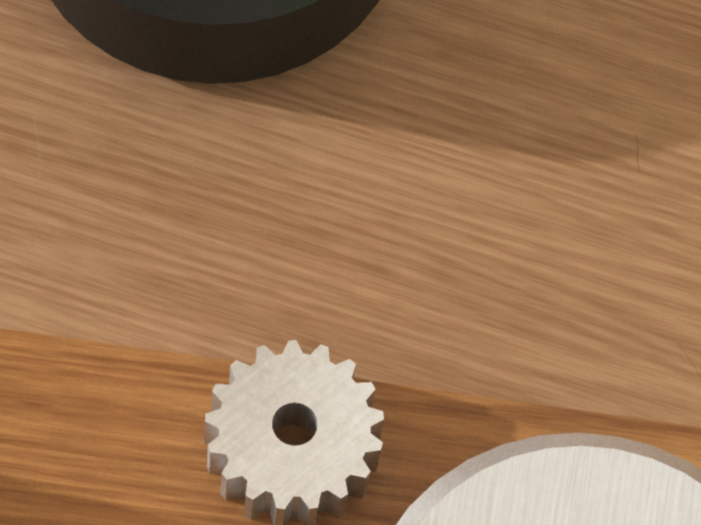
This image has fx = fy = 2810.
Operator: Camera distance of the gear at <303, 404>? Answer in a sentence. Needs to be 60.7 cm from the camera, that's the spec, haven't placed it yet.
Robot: That's 55.4 cm.
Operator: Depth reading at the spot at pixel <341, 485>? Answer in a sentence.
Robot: It's about 54.8 cm away.
